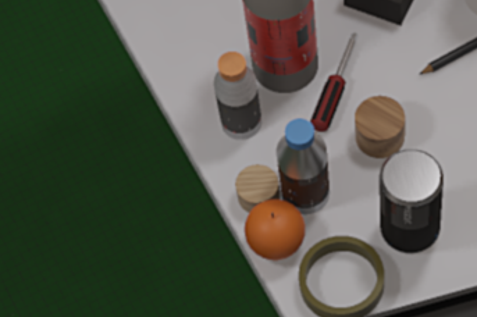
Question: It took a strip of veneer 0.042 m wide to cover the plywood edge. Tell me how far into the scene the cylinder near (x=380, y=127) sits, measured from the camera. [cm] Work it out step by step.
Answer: Actual size ≈ 5.3 cm
Edges: (355, 127), (403, 127)
Size in the image = 403 − 355 = 48 px
Focal length ≈ 1620 px
Depth = focal length × actual size ÷ size in the image = 1620 × 5.3 ÷ 48 = 178.9 cm
